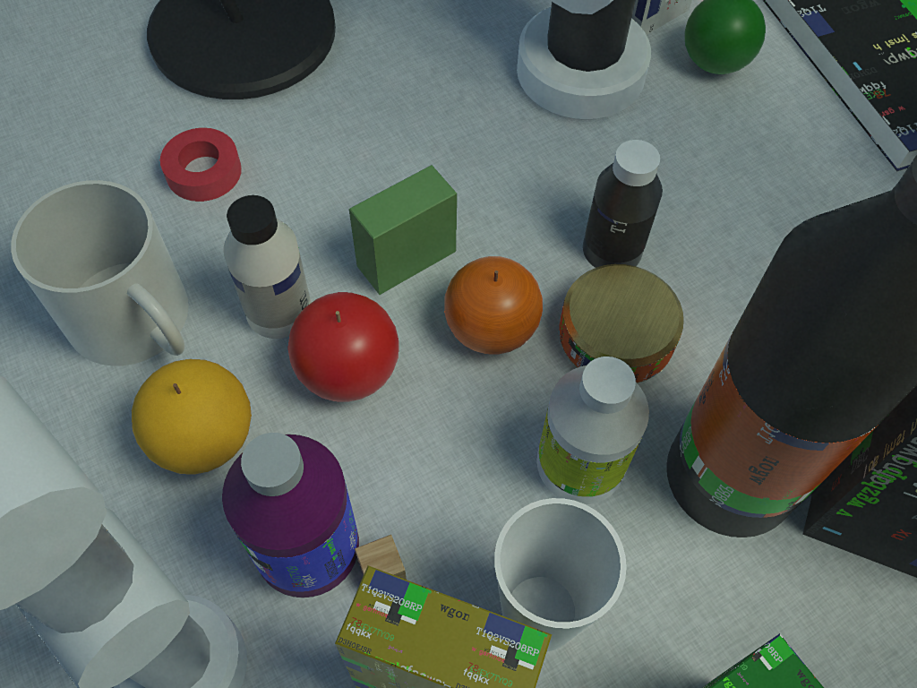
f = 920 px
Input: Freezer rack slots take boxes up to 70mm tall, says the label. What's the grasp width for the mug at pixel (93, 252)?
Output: 85mm.
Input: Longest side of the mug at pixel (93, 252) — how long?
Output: 129mm.
